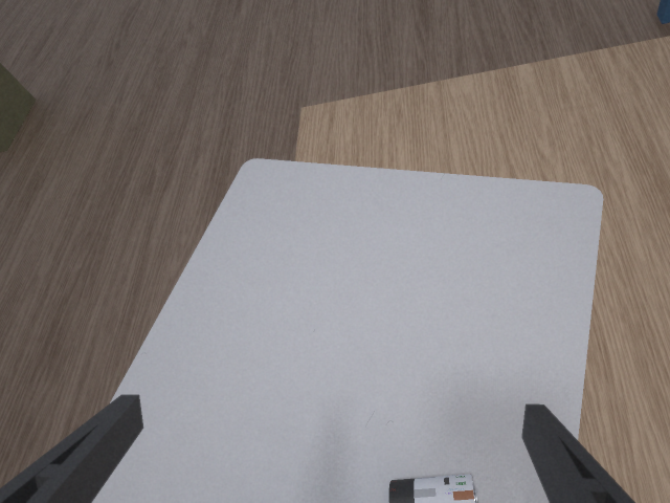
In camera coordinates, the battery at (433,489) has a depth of 35.1 centimetres.
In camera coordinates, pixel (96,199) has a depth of 186.1 centimetres.
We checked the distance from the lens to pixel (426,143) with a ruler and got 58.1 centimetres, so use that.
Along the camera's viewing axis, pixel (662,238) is 43.4 centimetres out.
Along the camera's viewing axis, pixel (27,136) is 224.7 centimetres out.
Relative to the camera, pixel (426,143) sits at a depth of 58.1 centimetres.
